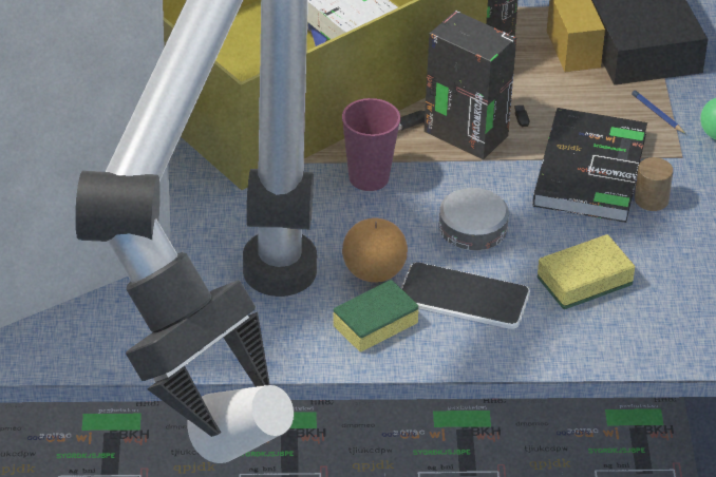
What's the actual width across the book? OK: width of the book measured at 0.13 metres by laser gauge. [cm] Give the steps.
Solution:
Real size = 13.0 cm (given)
There's nothing to calculate: the width is 13.0 cm.
